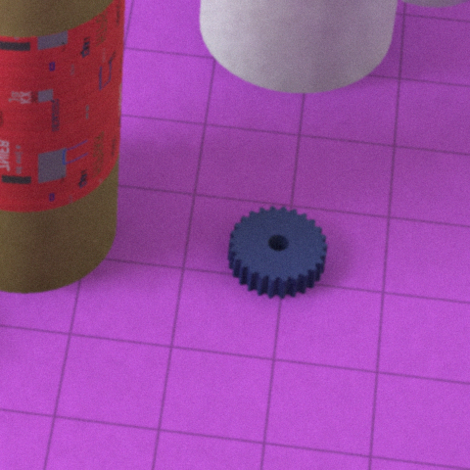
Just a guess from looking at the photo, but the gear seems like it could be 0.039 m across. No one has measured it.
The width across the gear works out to 0.031 m.
